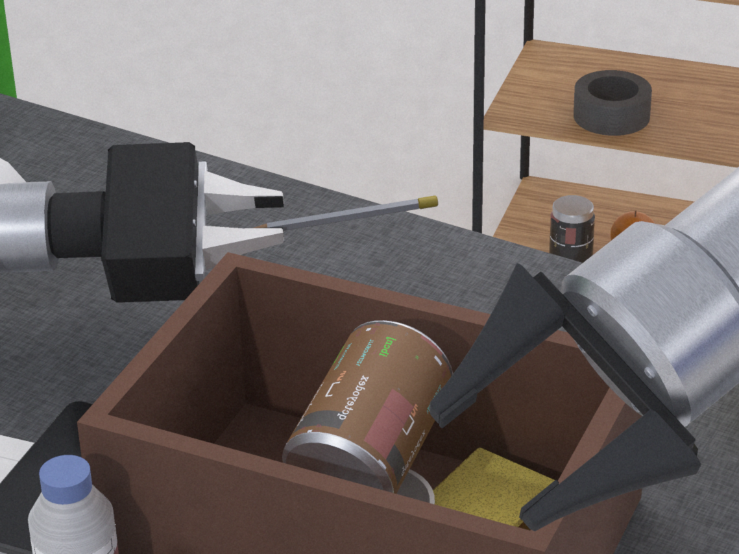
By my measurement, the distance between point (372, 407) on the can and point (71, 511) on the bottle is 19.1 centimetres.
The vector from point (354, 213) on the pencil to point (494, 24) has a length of 246.5 centimetres.
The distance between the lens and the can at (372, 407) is 121.7 centimetres.
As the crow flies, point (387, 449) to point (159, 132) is 237.7 centimetres.
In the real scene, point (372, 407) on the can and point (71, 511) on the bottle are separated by 19.1 centimetres, point to point.
